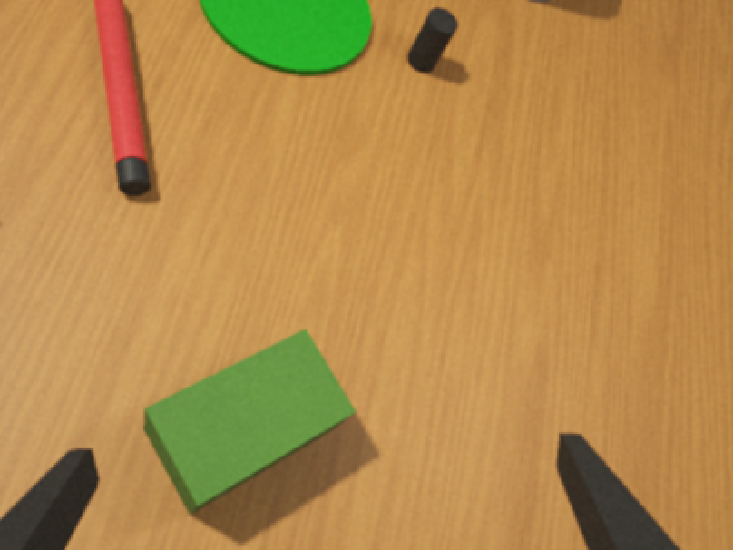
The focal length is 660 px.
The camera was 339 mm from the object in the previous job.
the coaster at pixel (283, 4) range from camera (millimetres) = 339
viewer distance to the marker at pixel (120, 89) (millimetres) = 280
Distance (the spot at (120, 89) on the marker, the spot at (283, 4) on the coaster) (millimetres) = 103
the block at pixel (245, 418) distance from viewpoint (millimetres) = 218
